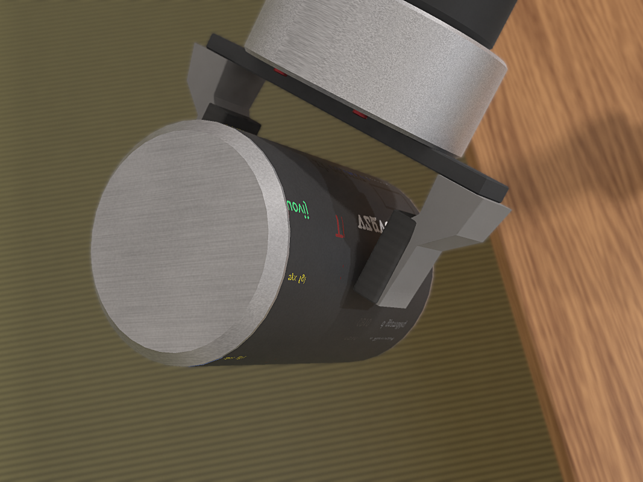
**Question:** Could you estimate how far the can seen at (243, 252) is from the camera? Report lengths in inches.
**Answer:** 10.6

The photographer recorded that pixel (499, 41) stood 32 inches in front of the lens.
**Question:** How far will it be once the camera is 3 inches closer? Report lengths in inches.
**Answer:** 29

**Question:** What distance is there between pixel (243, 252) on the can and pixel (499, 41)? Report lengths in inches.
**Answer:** 23.5

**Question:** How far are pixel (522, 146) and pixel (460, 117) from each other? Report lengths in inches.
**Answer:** 19

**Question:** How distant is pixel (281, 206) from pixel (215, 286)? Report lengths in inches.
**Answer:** 1.2

